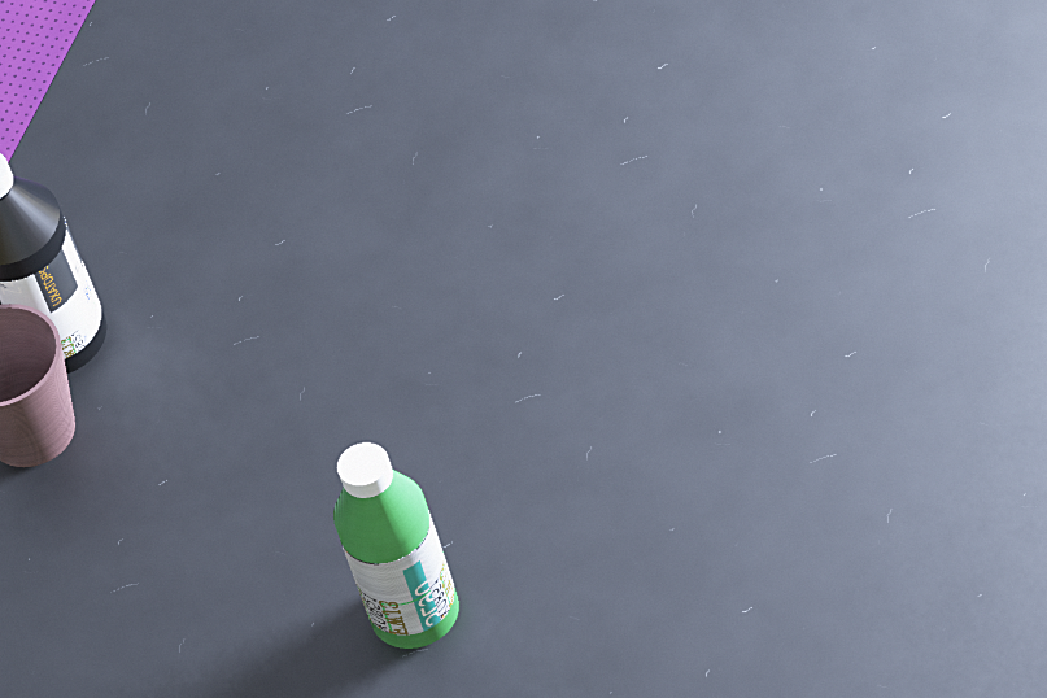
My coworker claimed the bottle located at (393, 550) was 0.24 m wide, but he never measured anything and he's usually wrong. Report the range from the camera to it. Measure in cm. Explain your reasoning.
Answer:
True size ≈ 5.4 cm
Edges: (348, 560), (435, 529)
Size in the image = √((435 − 348)² + (560 − 529)²) = 92 px
Focal length ≈ 4420 px
Distance from the camera = focal length × true size / size in the image = 4420 × 5.4 / 92 = 259.4 cm
